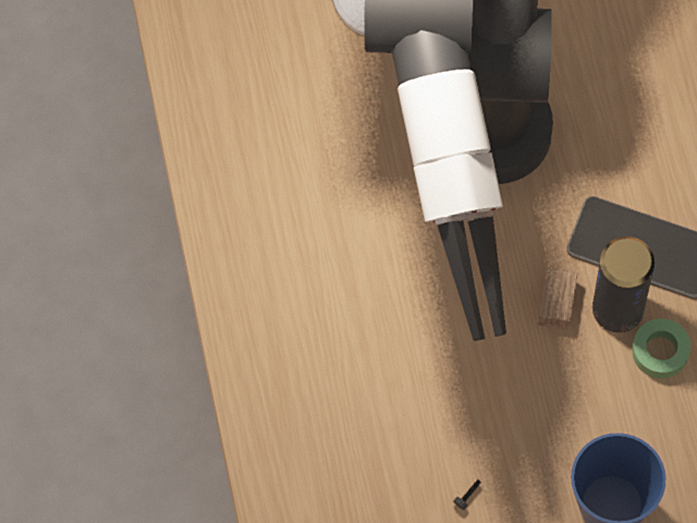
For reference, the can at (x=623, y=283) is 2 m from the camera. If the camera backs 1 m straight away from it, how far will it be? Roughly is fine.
3 m
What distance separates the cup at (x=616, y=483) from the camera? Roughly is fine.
2.1 m
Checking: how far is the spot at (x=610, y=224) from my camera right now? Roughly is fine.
2.1 m
